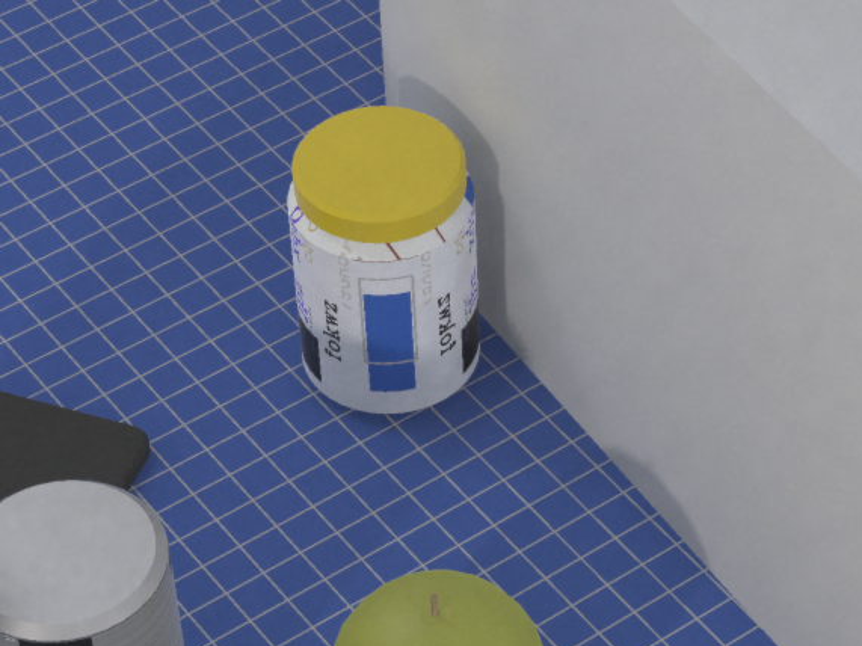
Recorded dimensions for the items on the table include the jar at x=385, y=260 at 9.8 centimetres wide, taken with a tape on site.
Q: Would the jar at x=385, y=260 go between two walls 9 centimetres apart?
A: no
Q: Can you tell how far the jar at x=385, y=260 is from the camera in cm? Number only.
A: 158.6
